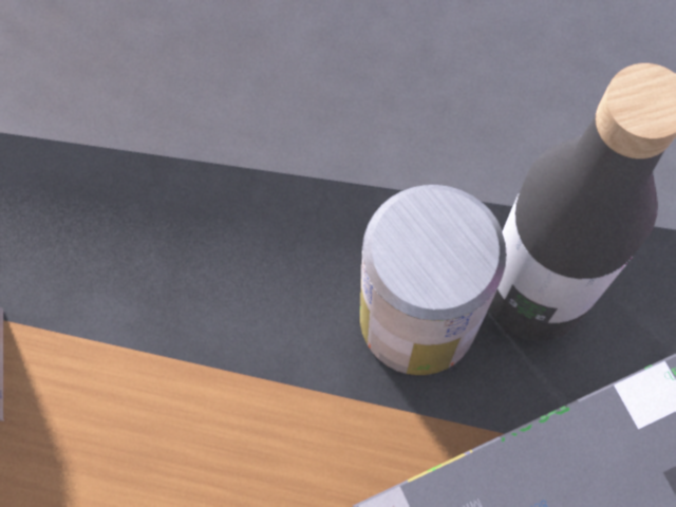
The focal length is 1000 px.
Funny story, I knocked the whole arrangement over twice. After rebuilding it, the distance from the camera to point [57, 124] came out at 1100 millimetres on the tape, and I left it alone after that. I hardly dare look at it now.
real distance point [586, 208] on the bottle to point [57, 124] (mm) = 824
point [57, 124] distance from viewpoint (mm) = 1100
